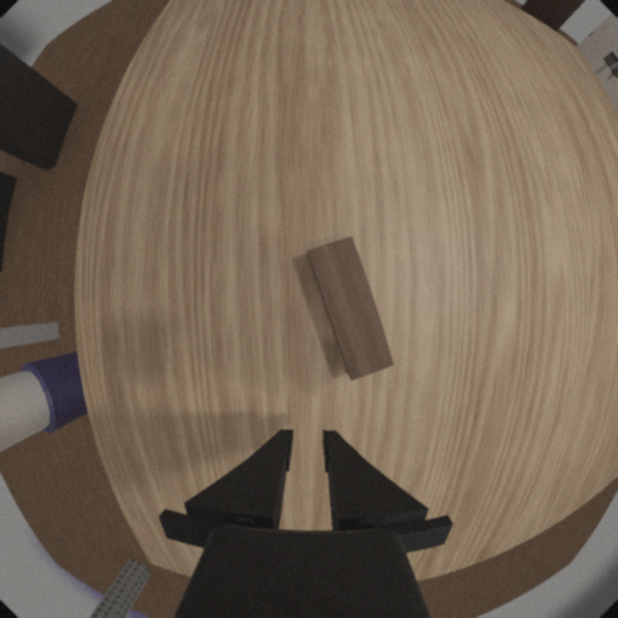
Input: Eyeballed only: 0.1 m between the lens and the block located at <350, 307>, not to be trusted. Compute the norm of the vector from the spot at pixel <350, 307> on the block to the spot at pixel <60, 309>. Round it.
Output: About 1.87 m.
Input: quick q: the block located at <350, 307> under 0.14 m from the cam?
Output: No.
